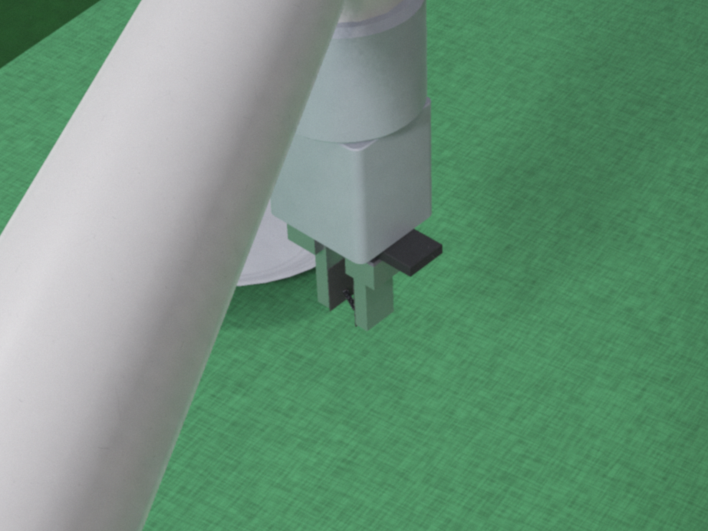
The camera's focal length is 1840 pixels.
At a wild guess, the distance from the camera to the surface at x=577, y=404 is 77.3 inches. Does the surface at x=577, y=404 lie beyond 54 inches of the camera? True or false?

False

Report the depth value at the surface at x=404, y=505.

Along the camera's viewing axis, the surface at x=404, y=505 is 38.1 inches out.

